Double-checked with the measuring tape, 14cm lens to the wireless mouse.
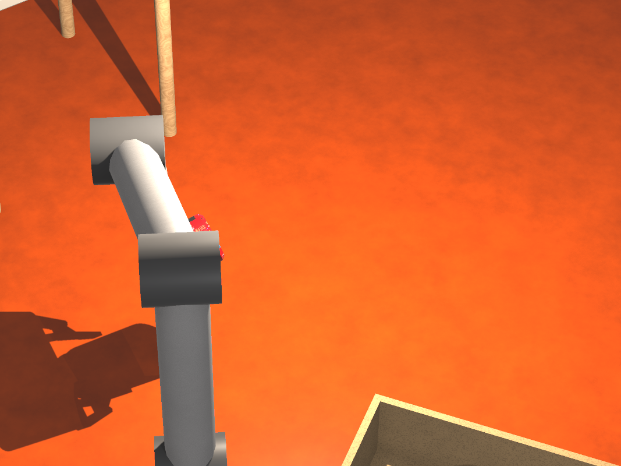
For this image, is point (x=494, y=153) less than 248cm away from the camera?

no

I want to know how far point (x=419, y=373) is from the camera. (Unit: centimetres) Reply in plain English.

Roughly 284cm.

